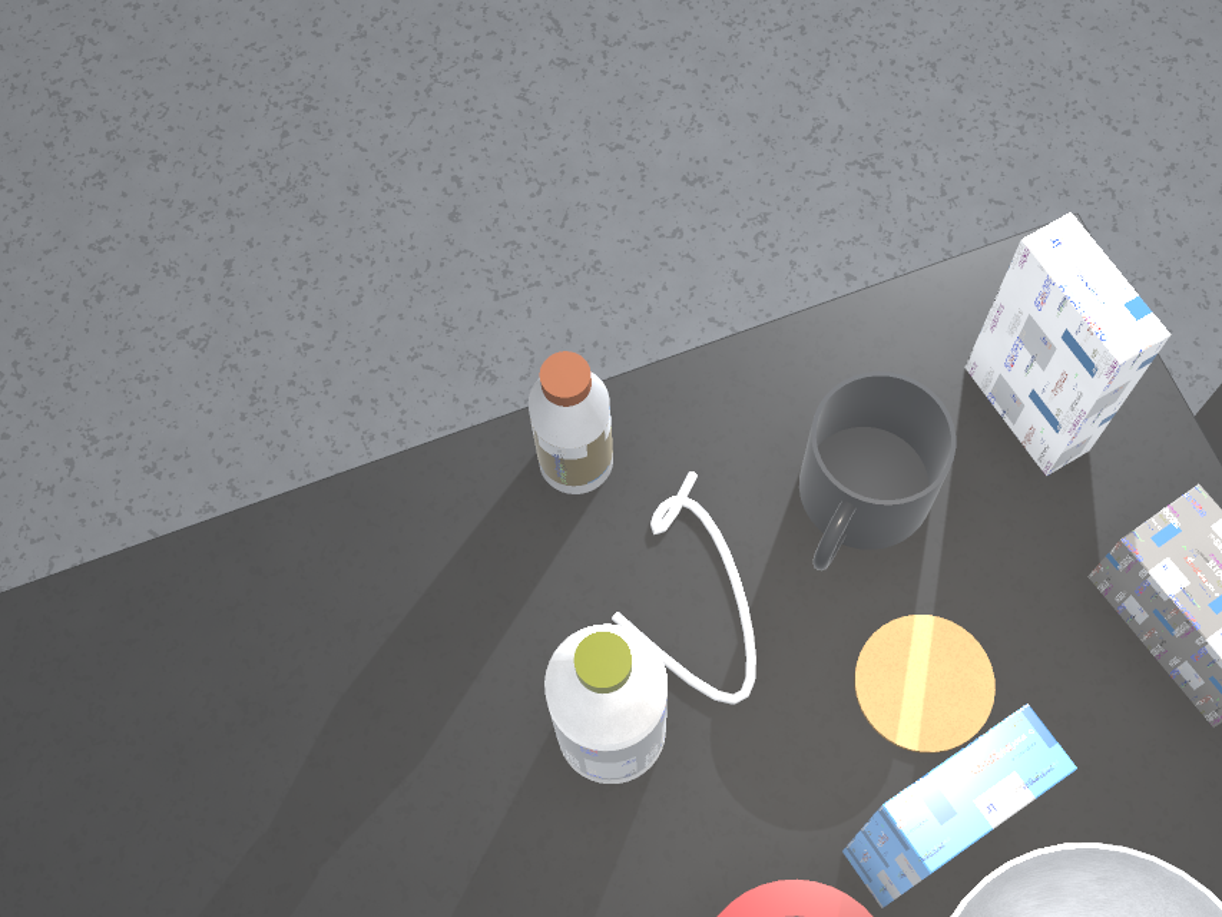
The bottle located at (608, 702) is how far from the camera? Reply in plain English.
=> The depth of the bottle located at (608, 702) is 31.3 in.
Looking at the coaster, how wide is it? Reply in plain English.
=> The true width of the coaster is 3.4 in.
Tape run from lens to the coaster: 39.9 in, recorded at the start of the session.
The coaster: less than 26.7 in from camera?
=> Nope
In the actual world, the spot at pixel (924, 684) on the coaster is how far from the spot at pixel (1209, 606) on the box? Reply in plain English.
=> The straight-line distance between the spot at pixel (924, 684) on the coaster and the spot at pixel (1209, 606) on the box is 7.4 in.
